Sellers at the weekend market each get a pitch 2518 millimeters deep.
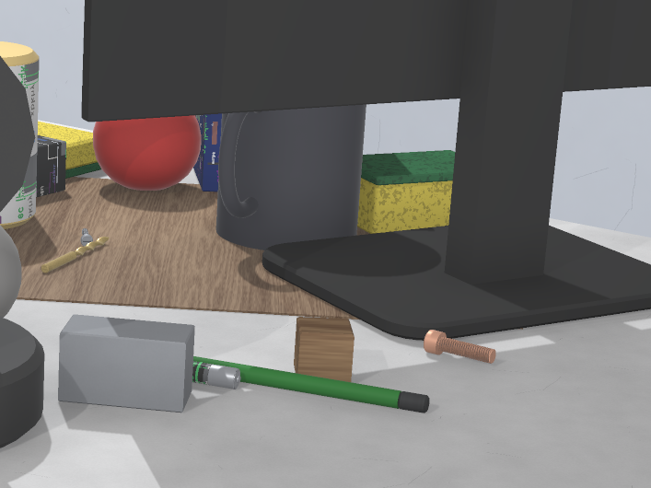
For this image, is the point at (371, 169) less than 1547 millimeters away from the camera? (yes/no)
Yes
